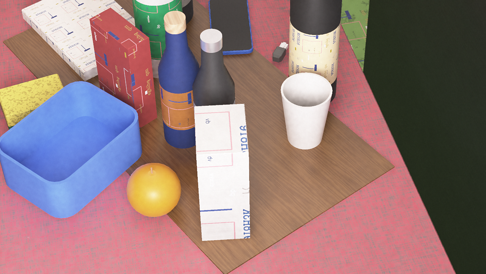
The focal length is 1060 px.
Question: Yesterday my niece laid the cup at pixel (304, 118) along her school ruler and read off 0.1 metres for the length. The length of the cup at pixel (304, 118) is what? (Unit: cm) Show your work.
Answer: Real size ~ 10.0 cm (given)
So the length is 10.0 cm.
